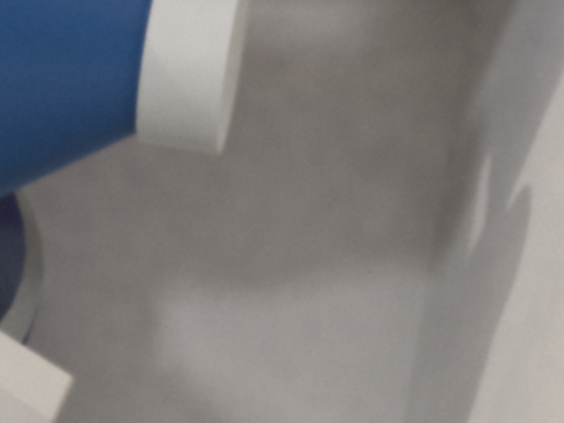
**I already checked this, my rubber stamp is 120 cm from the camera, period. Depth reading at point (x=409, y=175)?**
58.1 cm.

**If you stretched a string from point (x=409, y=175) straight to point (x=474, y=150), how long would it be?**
3 cm.

